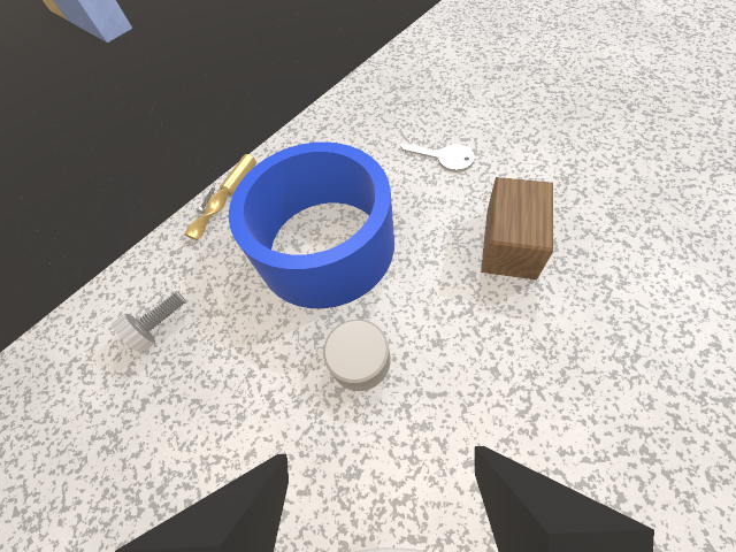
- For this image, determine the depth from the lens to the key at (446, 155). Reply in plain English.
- Roughly 28.3 cm.
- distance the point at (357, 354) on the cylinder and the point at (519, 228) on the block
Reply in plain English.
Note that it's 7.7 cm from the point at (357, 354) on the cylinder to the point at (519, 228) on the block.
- Using the given value, 7.7 cm.
